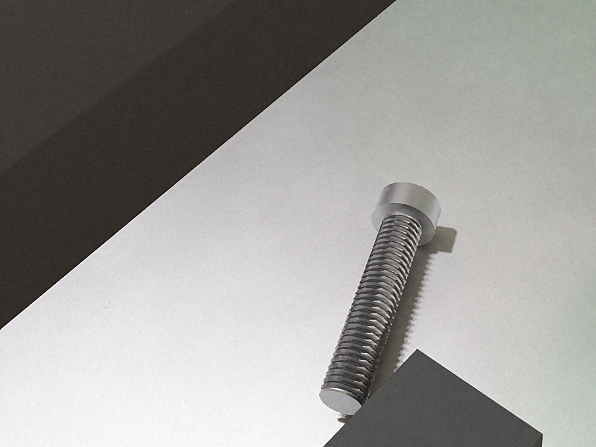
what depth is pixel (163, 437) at 26.8 centimetres.
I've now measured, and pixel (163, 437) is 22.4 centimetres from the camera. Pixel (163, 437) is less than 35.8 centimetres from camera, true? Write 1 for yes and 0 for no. 1
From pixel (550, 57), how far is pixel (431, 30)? 5.4 centimetres.
